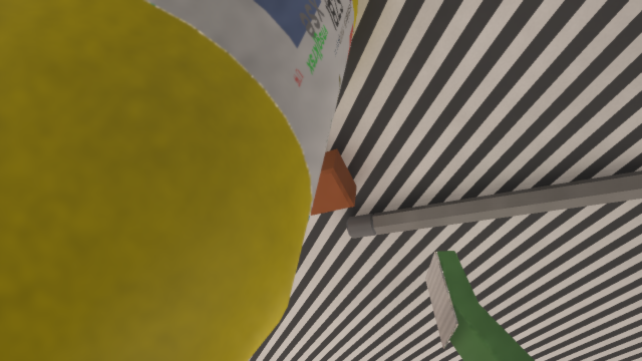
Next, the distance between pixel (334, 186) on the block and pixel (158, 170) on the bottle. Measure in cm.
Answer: They're about 11.1 cm apart.
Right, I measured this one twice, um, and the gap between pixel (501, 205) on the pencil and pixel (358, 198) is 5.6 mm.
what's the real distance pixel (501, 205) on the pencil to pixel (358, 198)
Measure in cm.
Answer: It looks closer to 5.6 cm, so I'd double-check that 5.6 mm.
